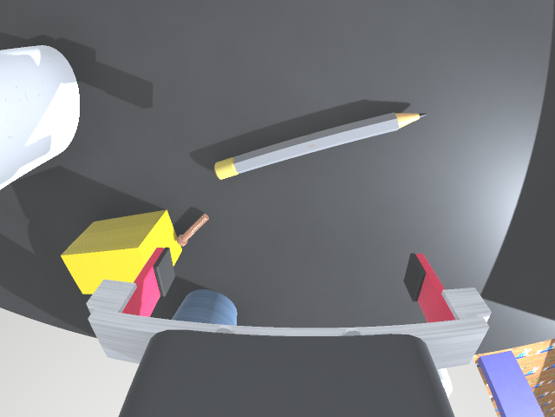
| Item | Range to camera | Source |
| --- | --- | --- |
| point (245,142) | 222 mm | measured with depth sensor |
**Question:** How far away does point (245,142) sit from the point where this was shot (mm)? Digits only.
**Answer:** 222

